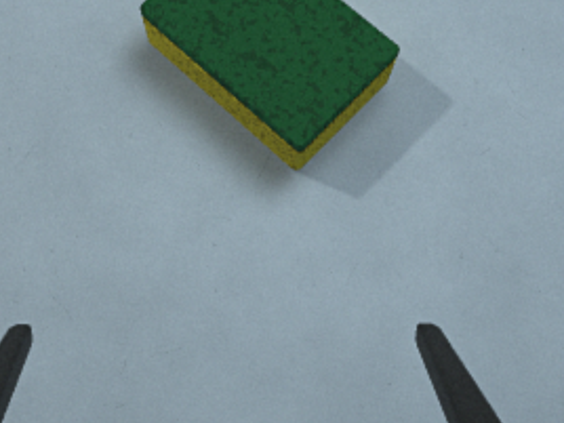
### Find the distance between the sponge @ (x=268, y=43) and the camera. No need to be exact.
34 cm

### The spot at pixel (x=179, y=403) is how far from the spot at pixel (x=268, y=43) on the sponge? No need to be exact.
17 cm

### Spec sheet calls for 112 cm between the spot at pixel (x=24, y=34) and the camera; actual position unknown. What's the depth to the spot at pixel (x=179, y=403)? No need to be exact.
33 cm

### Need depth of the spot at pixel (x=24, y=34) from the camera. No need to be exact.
38 cm

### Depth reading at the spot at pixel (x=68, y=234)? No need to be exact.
35 cm

